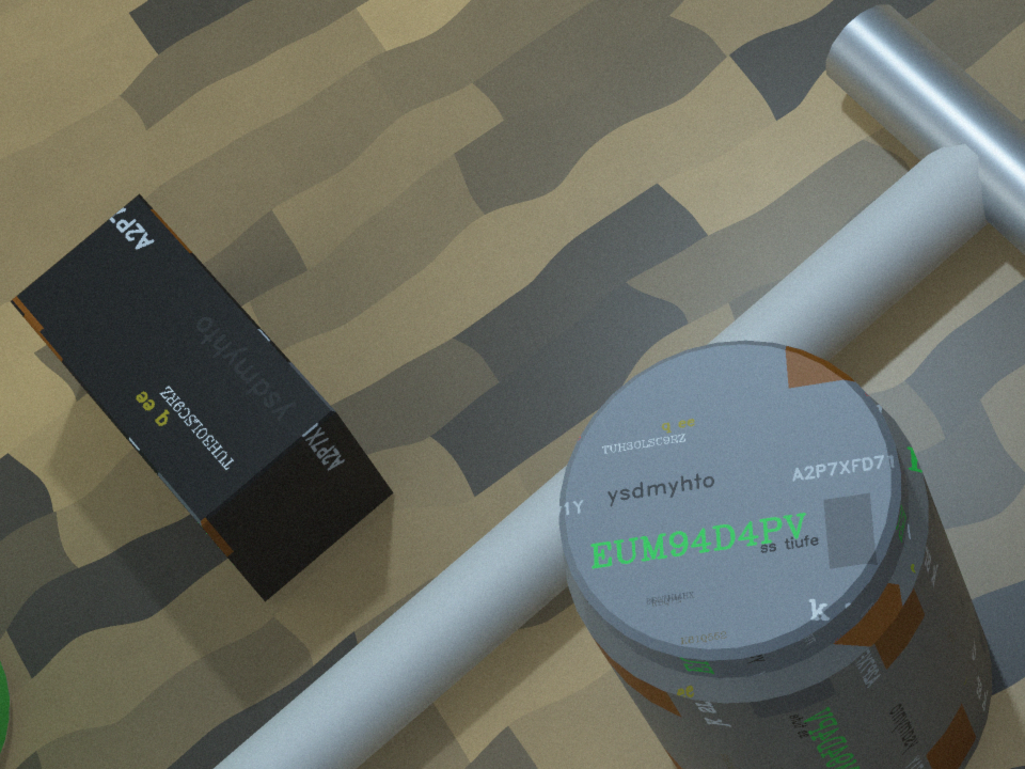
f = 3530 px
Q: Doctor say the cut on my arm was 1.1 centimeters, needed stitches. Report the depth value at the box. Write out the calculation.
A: True size ≈ 10.9 cm
Edges: (78, 245), (332, 544)
Apparent size = √((332 - 78)² + (544 - 245)²) = 392 px
Distance = focal length × true size / apparent size = 3530 × 10.9 / 392 = 98.2 cm
